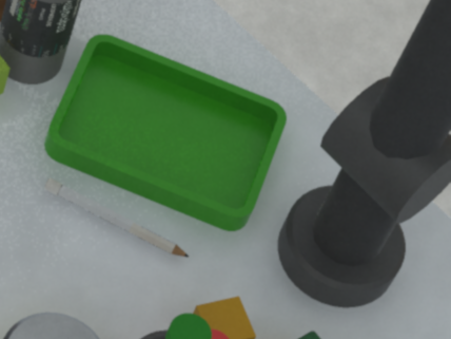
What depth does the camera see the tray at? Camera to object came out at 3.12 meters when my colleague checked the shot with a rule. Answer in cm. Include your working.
Distance from the camera = 312.0 cm (from the question)
There's nothing to calculate: the depth is 312.0 cm.
